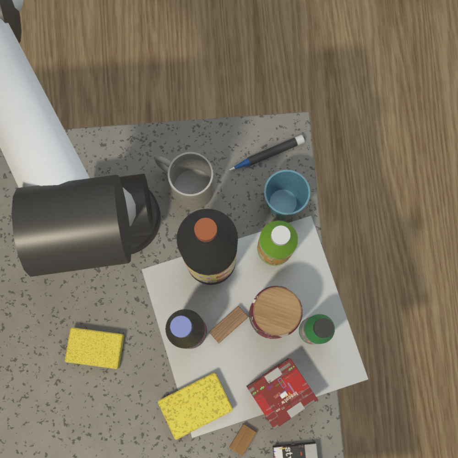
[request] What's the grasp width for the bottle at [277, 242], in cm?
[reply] ~6.1 cm.
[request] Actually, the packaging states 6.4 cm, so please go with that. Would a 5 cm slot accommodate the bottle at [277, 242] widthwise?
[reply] No.
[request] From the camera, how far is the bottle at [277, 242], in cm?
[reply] ~111.8 cm.
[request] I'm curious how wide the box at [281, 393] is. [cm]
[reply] ~8.9 cm.
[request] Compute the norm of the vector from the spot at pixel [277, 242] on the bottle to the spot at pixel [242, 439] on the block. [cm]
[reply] ~36 cm.
